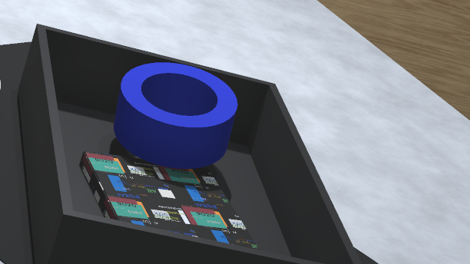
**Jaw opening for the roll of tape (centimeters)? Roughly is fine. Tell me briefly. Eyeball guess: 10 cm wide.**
The roll of tape has a width of 11 cm.

